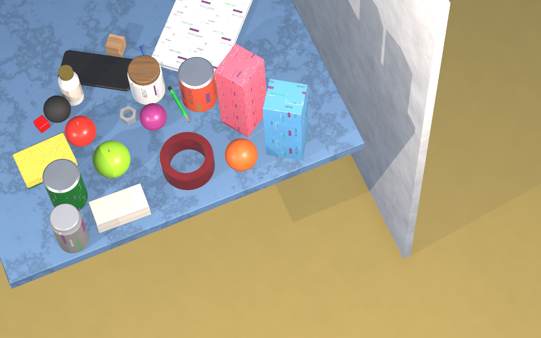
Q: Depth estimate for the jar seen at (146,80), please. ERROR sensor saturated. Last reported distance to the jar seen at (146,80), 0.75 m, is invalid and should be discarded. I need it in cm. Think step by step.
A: Physical span ≈ 7.0 cm
Opposite edges: (129, 83), (162, 76)
Apparent span = √((162 − 129)² + (83 − 76)²) = 34 px
Focal length ≈ 1400 px
Distance from the camera = focal length × physical span / apparent span = 1400 × 7.0 / 34 = 288.2 cm
